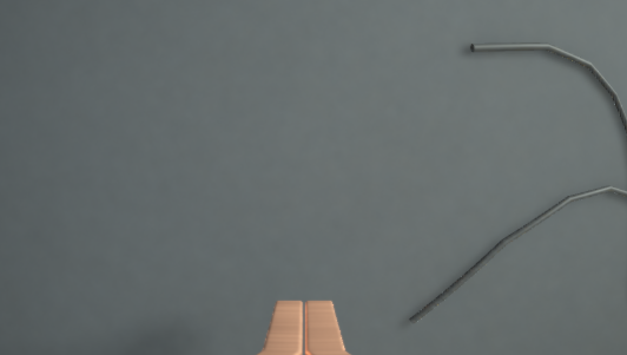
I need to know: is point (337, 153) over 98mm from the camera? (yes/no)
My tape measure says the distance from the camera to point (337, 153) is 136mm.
Yes
